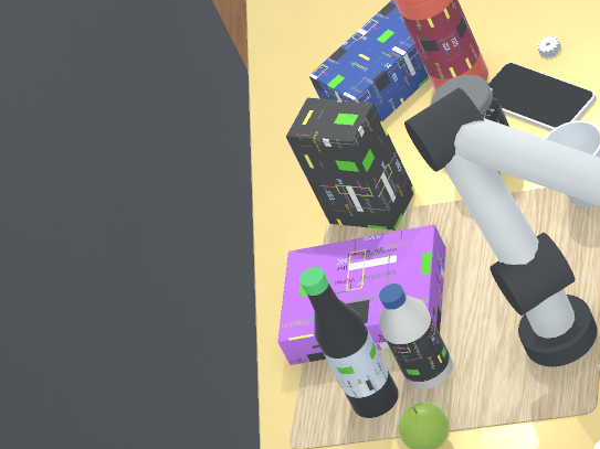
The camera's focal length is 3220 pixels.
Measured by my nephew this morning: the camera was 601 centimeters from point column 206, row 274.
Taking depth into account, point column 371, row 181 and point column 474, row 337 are 30 centimeters apart.
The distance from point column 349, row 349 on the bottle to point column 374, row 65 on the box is 67 centimeters.
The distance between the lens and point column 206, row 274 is 601 centimeters.
